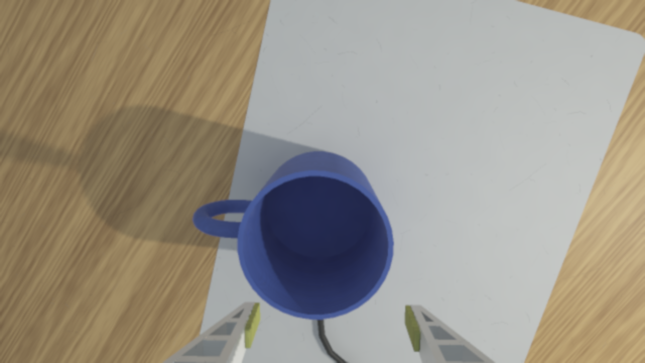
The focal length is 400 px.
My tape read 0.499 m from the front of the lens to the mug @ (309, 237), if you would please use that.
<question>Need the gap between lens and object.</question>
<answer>0.499 m</answer>
